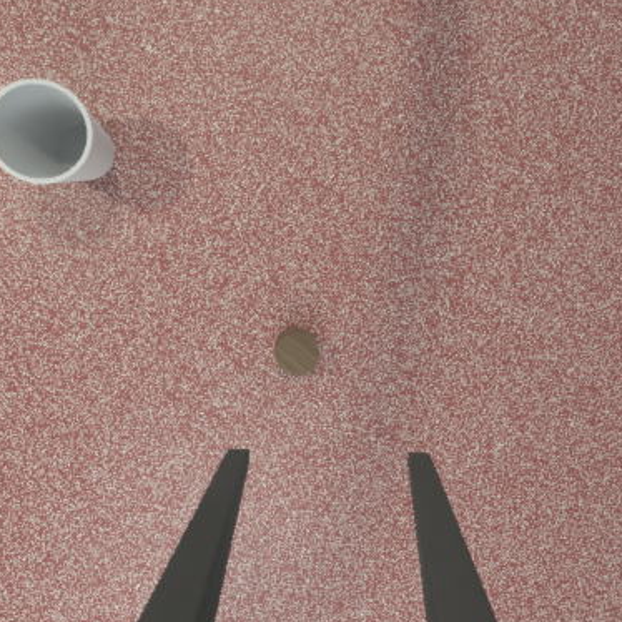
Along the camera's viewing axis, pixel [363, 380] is 47.8 cm out.
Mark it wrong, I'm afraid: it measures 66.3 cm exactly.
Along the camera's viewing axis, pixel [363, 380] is 66.3 cm out.
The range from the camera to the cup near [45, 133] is 54.9 cm.
